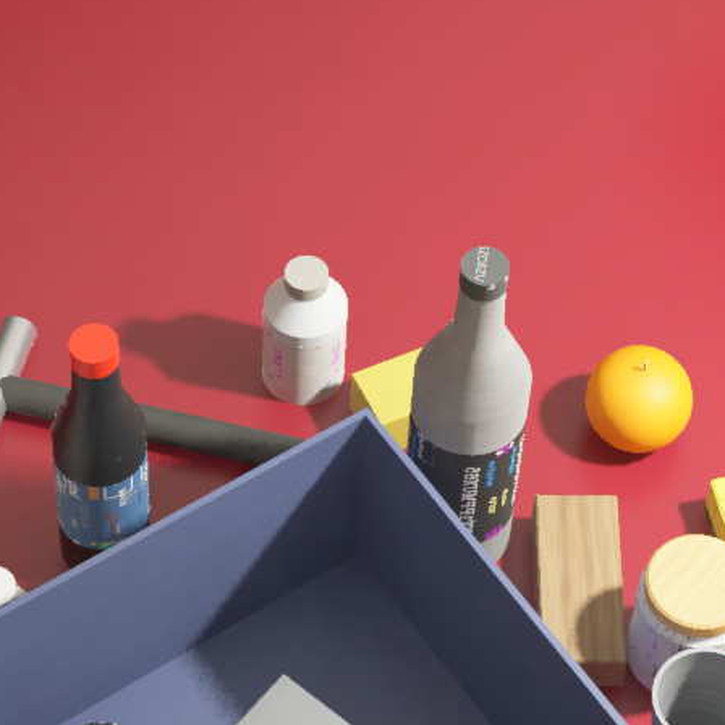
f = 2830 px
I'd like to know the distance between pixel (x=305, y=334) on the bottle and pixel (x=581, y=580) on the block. approximately 0.25 m
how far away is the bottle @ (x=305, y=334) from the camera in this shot approximately 1.95 m
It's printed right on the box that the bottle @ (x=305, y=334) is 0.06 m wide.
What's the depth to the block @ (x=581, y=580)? approximately 2.02 m
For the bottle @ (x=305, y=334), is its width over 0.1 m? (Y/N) N
